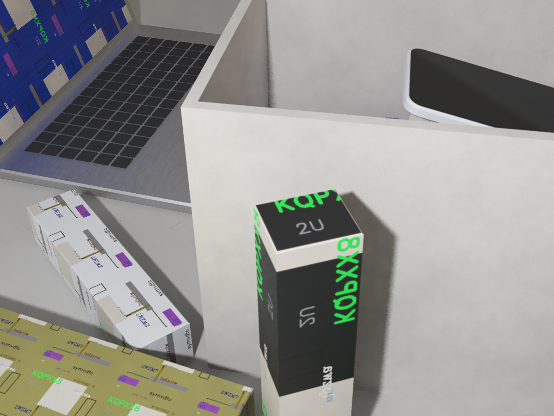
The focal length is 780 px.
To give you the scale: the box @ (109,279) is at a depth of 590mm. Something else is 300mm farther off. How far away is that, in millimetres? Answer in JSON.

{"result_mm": 890}

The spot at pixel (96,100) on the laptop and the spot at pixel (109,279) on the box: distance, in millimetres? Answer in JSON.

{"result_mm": 321}

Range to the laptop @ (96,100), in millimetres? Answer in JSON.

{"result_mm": 851}

